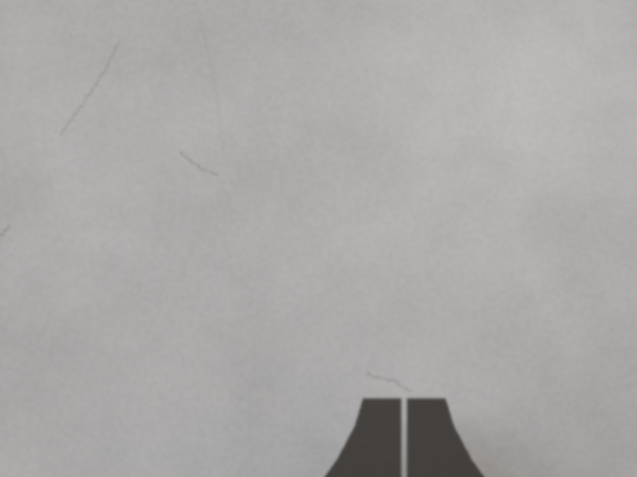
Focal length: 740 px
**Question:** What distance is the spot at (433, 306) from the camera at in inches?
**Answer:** 5.1 in

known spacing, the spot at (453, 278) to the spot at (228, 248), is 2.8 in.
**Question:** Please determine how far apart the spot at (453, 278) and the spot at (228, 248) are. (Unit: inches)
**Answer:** 2.8 in

